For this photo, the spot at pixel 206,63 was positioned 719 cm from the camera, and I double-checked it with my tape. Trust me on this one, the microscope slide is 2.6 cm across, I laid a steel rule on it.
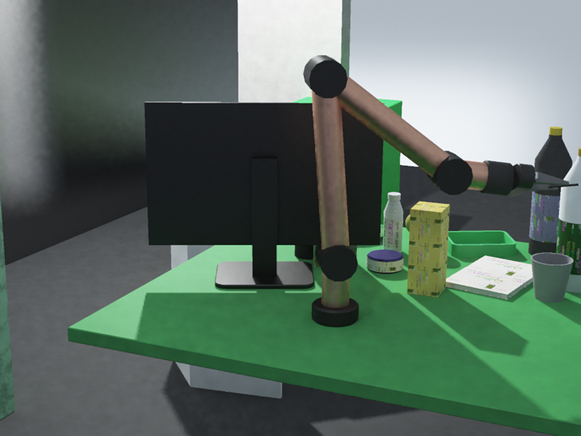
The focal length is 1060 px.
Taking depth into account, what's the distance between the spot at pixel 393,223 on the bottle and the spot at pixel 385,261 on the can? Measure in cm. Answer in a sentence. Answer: The vector from the spot at pixel 393,223 on the bottle to the spot at pixel 385,261 on the can has a length of 18 cm.
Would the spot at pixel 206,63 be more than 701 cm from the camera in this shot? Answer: Yes
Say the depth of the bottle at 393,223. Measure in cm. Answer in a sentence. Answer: The camera sees the bottle at 393,223 at a depth of 275 cm.
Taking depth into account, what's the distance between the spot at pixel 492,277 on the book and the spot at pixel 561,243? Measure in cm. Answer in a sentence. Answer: As the crow flies, the spot at pixel 492,277 on the book to the spot at pixel 561,243 is 18 cm.
